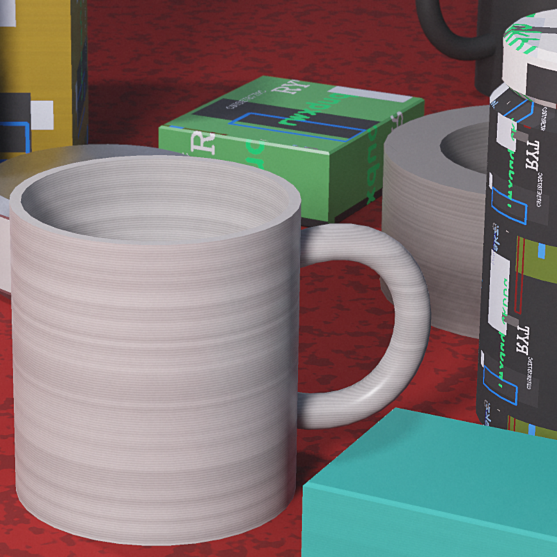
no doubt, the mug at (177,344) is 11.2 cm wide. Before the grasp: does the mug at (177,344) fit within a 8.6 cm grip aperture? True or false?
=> false
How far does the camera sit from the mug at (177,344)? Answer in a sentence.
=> It's 61.2 cm away.
